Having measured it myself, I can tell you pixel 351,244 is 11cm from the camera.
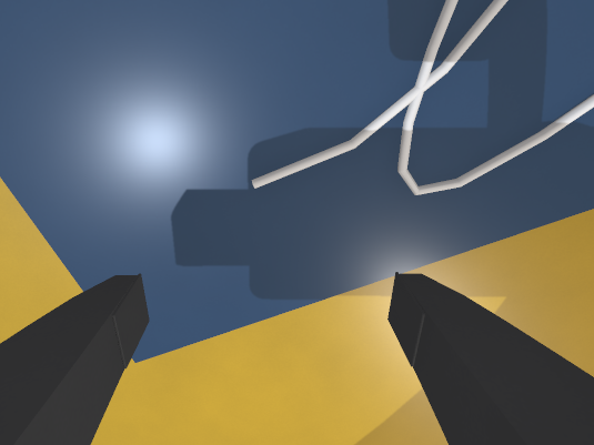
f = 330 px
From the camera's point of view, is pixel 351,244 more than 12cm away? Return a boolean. false
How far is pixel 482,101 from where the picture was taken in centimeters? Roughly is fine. approximately 10cm
